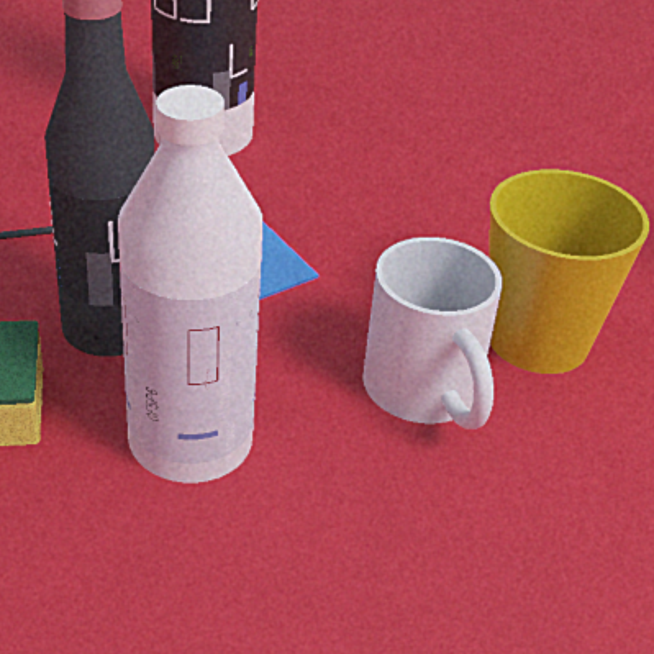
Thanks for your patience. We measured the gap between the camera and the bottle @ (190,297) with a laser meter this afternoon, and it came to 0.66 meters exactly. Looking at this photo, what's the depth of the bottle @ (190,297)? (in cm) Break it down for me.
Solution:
Distance from the camera ≈ 66.0 cm (given)
There's nothing to calculate: the depth is 66.0 cm.
